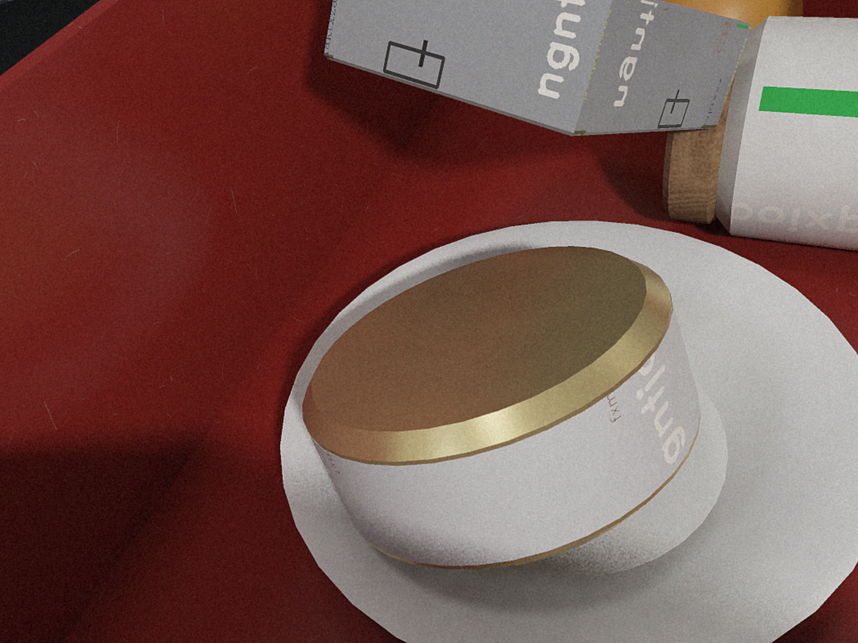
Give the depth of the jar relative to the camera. 8.8 inches
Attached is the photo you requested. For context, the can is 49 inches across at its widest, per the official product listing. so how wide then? Roughly 3 inches. The 49 inches figure must have the wrong number or unit.
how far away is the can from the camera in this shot 6.2 inches
